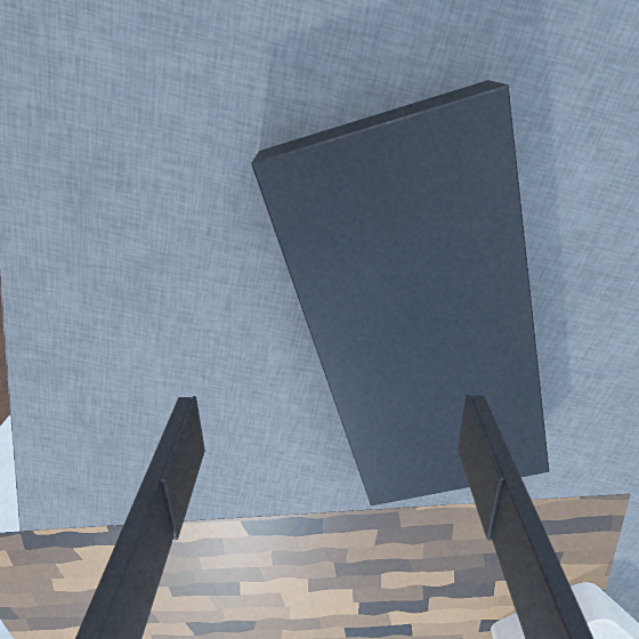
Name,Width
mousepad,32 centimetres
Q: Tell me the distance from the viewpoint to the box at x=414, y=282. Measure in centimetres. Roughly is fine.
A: 23 centimetres
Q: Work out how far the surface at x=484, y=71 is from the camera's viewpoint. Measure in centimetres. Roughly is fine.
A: 22 centimetres
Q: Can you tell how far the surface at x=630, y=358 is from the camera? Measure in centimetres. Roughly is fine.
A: 28 centimetres
